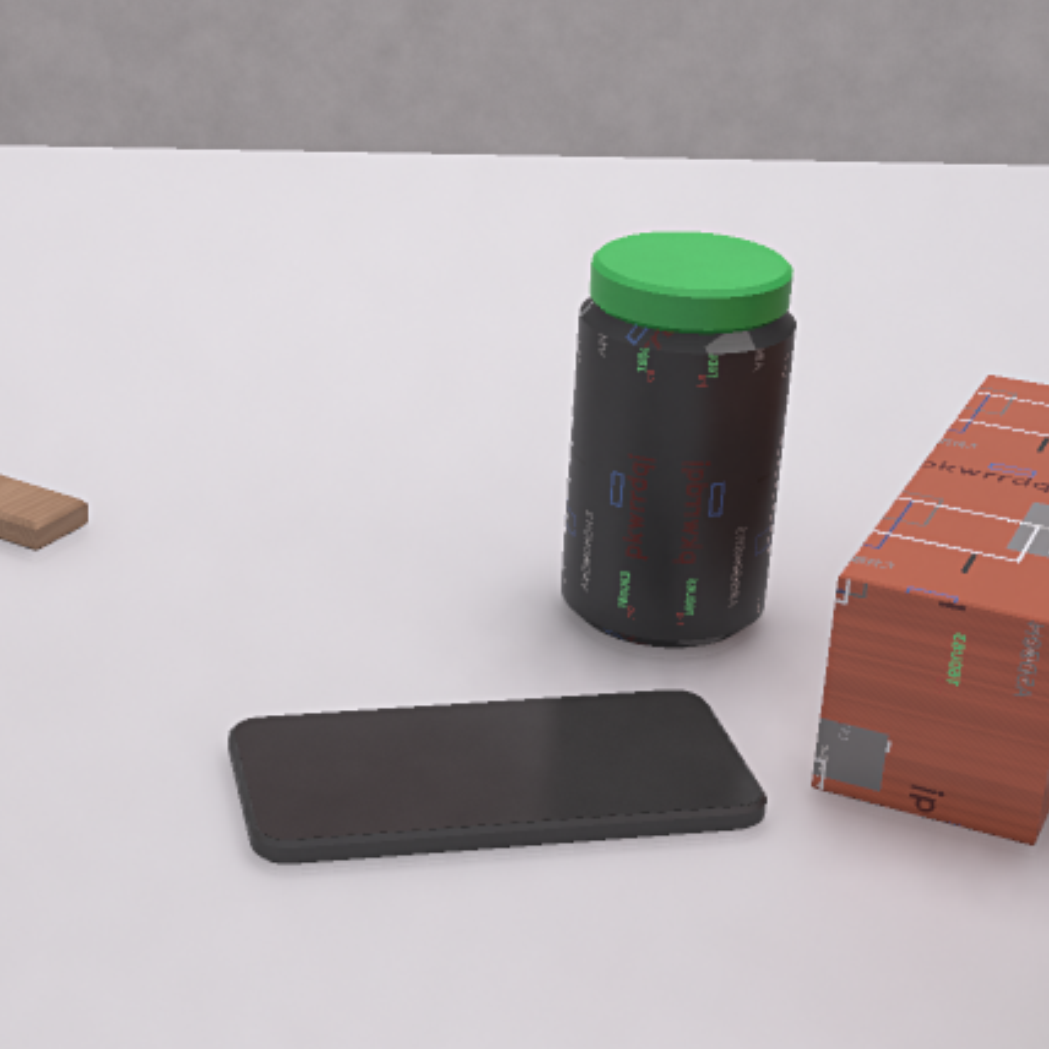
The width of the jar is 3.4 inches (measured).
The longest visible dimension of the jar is 6.9 inches.
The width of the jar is 3.4 inches.
